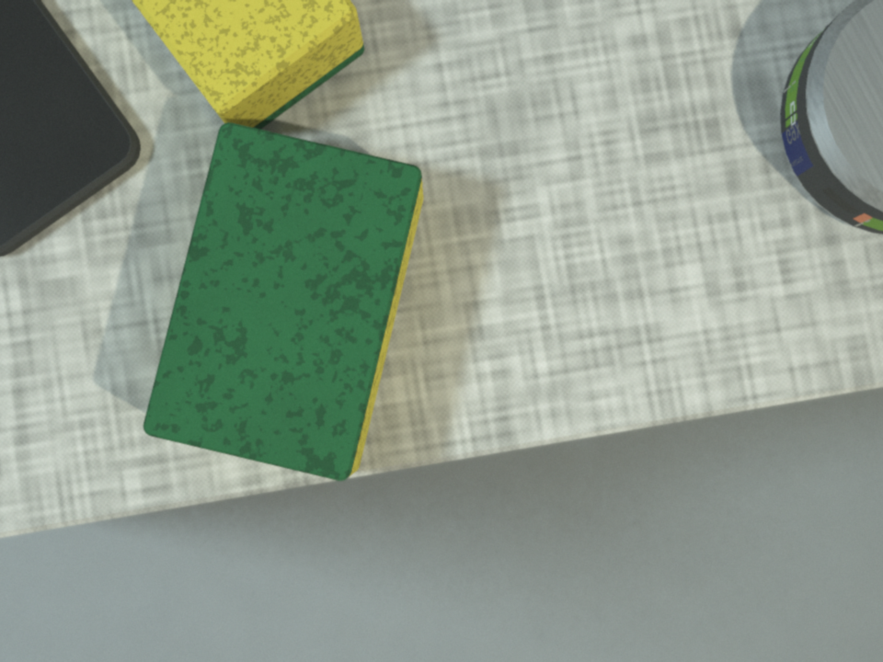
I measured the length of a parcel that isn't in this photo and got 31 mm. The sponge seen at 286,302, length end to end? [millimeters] about 105 mm
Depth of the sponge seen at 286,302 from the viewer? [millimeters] about 324 mm
